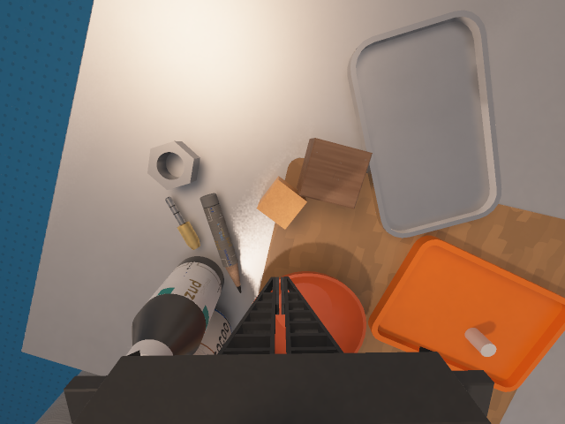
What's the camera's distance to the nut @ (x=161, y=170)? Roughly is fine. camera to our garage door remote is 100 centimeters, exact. about 26 centimeters
